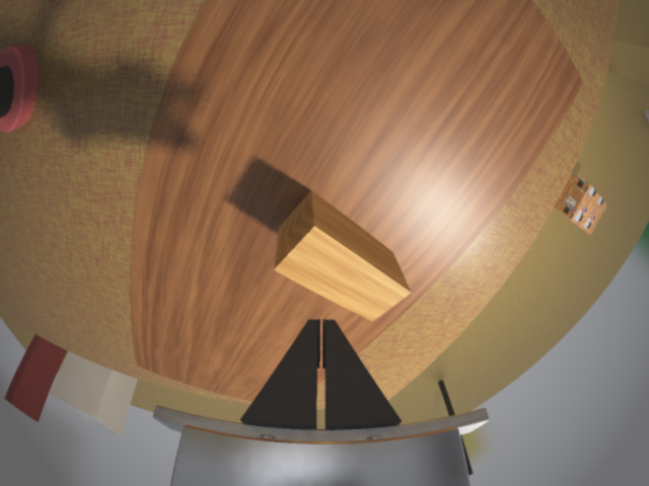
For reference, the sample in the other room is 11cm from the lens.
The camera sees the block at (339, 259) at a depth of 16.9cm.
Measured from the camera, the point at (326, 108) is 16.2cm away.
